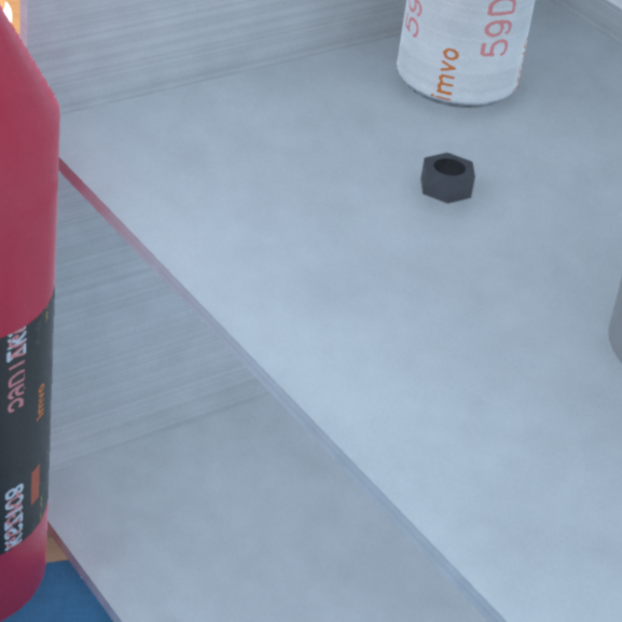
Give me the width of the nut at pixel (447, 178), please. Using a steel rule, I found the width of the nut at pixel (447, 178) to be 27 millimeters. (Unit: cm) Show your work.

Physical span = 2.7 cm (your figure)
Answer: 2.7 cm
